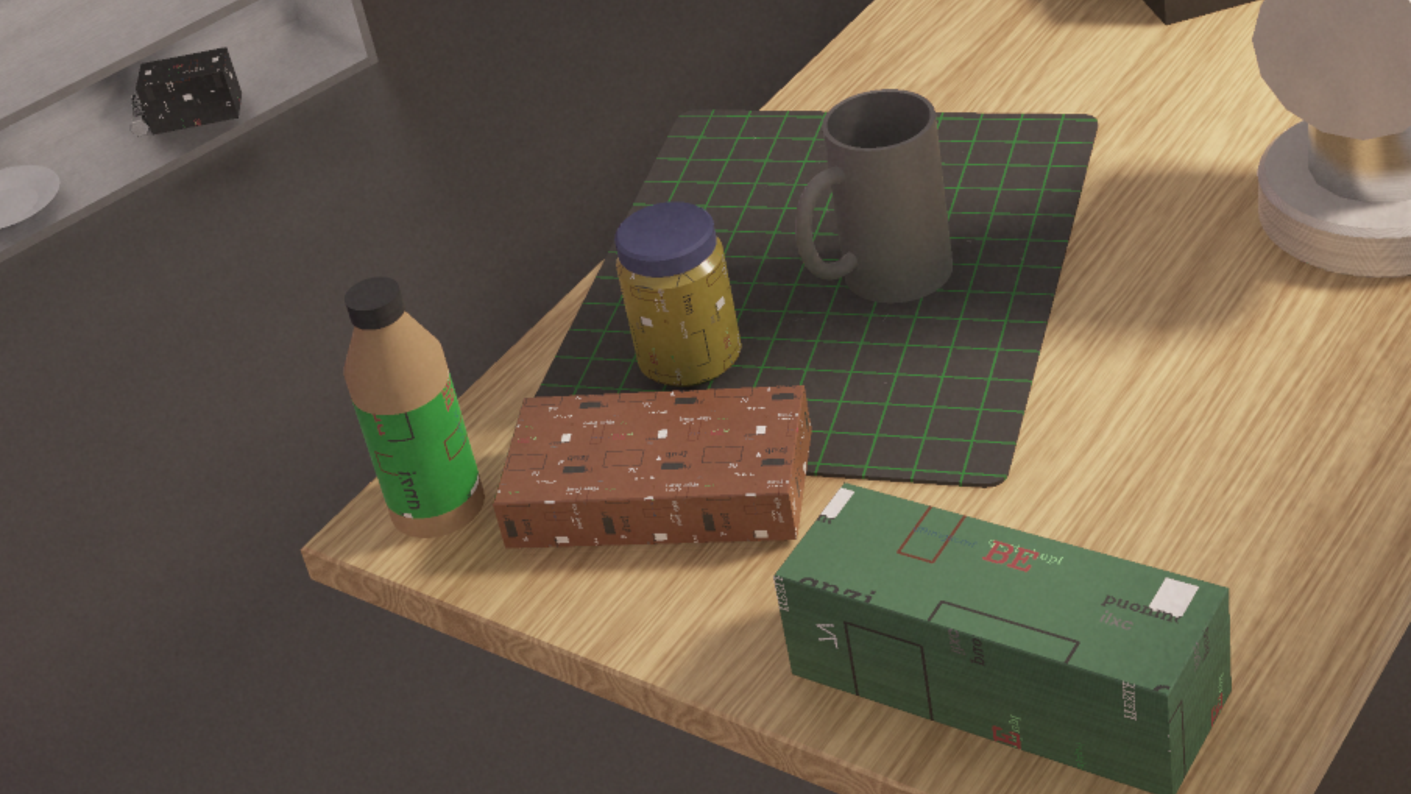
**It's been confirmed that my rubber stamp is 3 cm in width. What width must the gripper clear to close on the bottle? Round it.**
I'd estimate 5 cm.

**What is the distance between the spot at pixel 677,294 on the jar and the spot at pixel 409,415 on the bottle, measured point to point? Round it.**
About 17 cm, straight-line.

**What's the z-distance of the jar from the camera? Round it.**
I'd say 126 cm.

